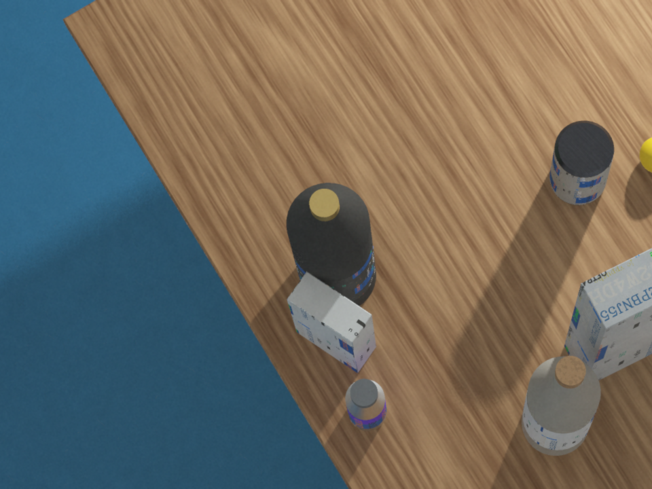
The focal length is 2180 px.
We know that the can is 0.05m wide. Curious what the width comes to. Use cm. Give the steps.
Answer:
Real size = 5.0 cm (your figure)
There's nothing to calculate: the width is 5.0 cm.
